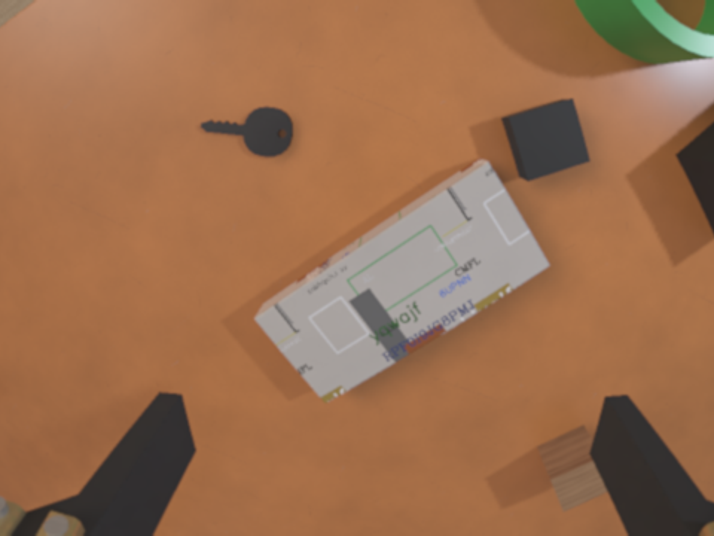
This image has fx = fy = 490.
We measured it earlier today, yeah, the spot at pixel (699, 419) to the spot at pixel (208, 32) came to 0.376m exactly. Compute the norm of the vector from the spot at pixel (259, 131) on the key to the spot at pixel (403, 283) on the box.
~0.098m
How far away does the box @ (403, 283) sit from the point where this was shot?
~0.219m
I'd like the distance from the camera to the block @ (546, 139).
~0.2m
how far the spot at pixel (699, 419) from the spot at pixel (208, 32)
0.376m
